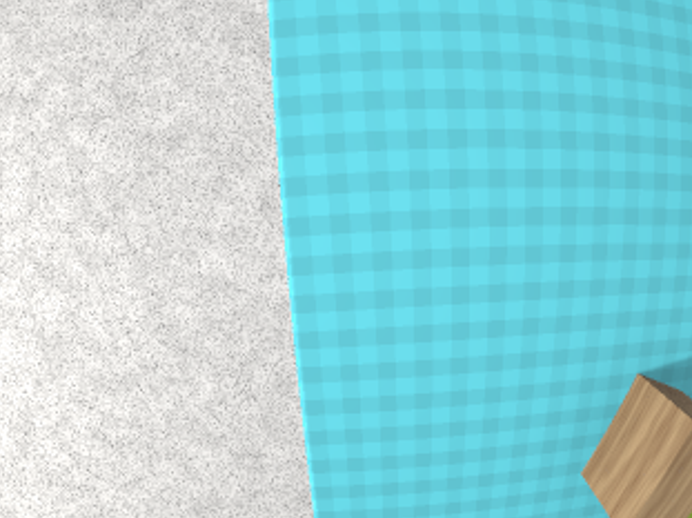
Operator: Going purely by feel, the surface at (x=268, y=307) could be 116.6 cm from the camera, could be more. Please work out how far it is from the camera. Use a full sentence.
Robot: The range from the camera to the surface at (x=268, y=307) is 115.7 cm.
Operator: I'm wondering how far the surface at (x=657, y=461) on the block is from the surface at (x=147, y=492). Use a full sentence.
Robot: The straight-line distance between the surface at (x=657, y=461) on the block and the surface at (x=147, y=492) is 142.3 cm.
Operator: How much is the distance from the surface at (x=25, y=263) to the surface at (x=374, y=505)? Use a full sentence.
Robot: The Euclidean distance from the surface at (x=25, y=263) to the surface at (x=374, y=505) measures 124.3 cm.
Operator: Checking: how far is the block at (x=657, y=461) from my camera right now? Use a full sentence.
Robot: The z-distance from the camera to the block at (x=657, y=461) is 17.4 cm.
